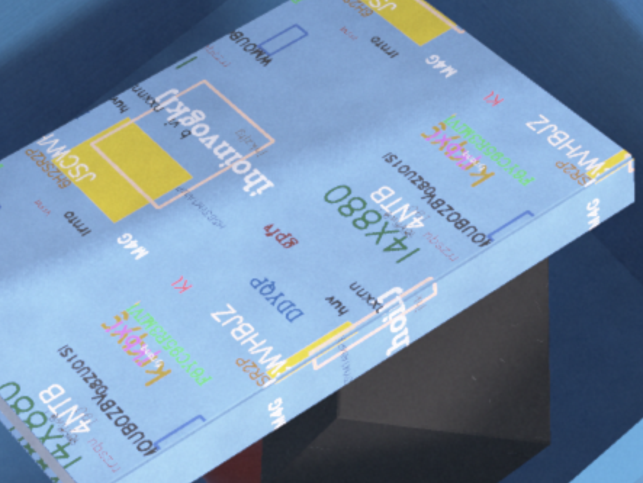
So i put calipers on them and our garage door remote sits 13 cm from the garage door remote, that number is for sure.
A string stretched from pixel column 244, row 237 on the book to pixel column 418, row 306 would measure 6 cm.
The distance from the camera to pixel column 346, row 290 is 72 cm.
